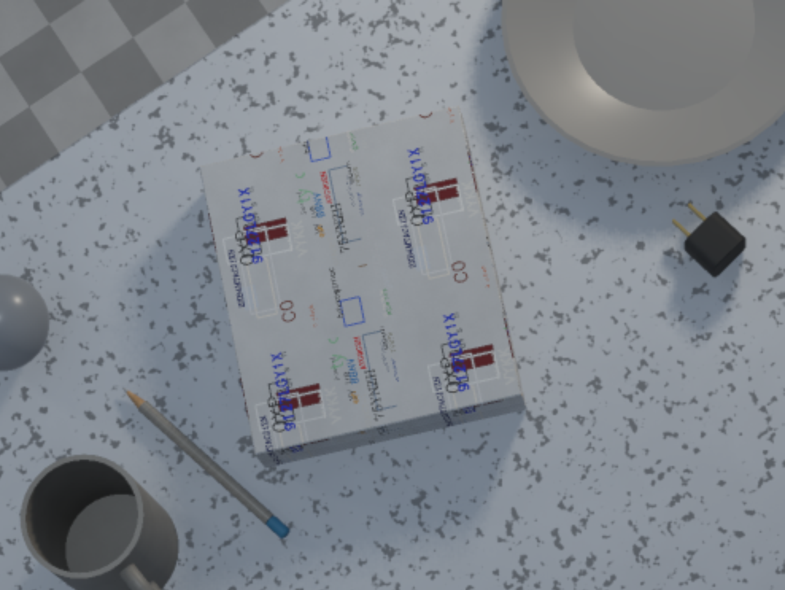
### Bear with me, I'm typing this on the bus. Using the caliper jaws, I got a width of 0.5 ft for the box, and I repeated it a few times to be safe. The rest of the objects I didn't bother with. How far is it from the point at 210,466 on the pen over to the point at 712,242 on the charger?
1 ft

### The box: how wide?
0.5 ft

